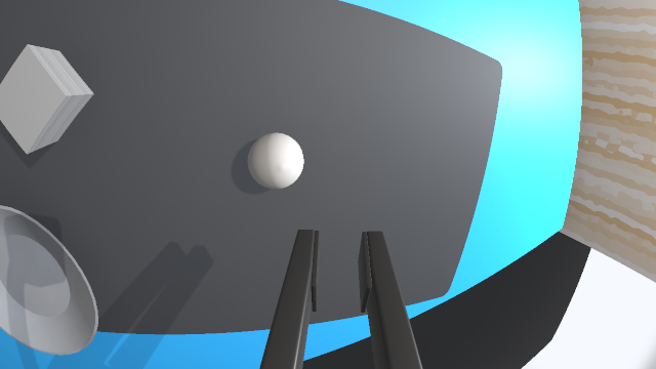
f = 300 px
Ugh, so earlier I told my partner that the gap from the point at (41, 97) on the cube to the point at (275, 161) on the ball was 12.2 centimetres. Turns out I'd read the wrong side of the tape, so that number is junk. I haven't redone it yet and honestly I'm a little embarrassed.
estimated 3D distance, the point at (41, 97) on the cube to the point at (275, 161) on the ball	17 centimetres
